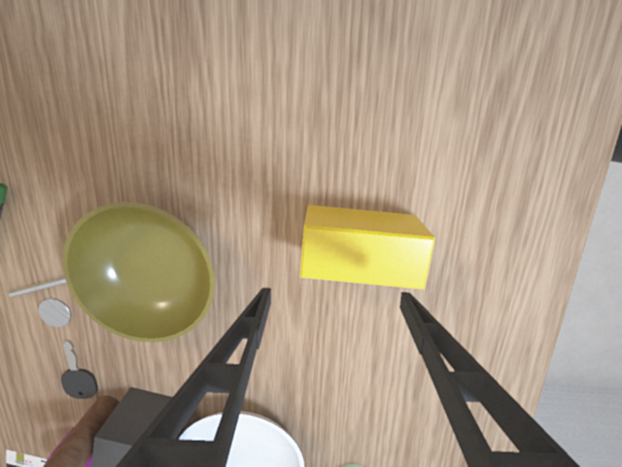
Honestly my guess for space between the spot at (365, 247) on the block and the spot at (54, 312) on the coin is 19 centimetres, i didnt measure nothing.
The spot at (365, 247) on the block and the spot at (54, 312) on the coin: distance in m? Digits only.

0.241

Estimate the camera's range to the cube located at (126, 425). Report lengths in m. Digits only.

0.264

